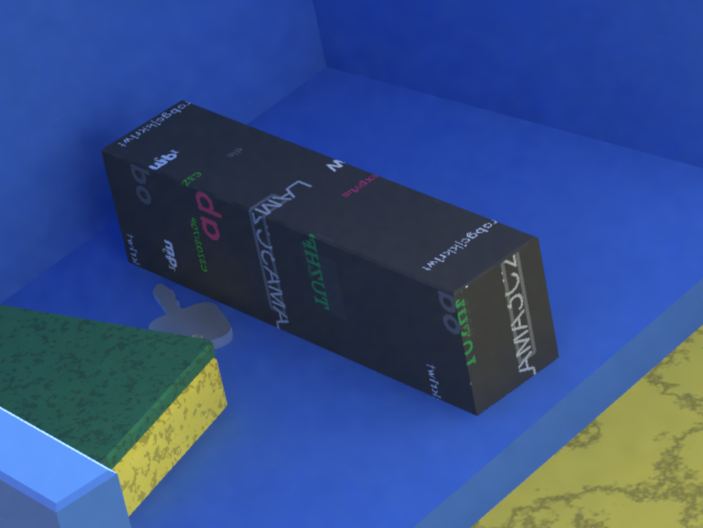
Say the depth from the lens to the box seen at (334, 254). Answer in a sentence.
In camera coordinates, the box seen at (334, 254) has a depth of 116.5 cm.
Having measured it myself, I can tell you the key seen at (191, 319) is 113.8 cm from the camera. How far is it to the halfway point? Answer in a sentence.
Going by the figure you gave, it's 56.9 cm.
